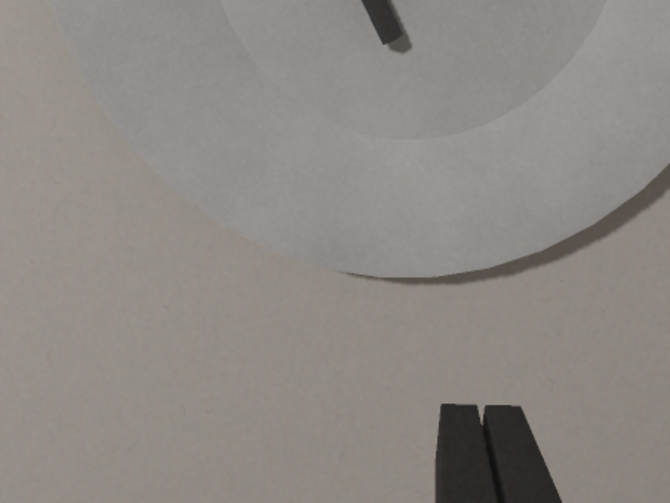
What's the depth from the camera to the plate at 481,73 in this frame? 25.6 cm
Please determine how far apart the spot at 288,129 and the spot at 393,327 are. 9.8 cm
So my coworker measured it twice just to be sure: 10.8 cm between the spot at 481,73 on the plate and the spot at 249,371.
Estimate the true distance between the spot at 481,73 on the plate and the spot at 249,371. 10.8 cm
